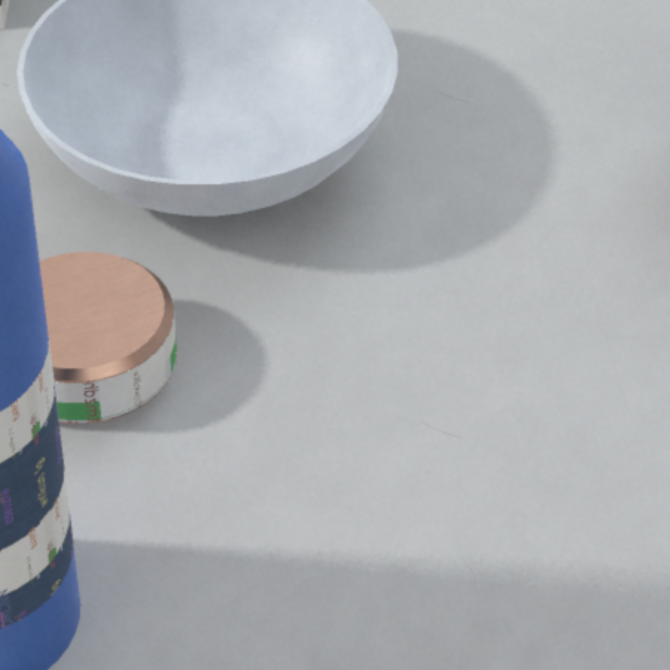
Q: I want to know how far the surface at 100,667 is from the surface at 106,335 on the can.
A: 16.2 centimeters.
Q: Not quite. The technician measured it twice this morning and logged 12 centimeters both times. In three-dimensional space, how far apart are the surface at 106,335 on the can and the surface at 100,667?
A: 12 centimeters.
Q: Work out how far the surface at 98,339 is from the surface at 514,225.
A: 16.9 centimeters.
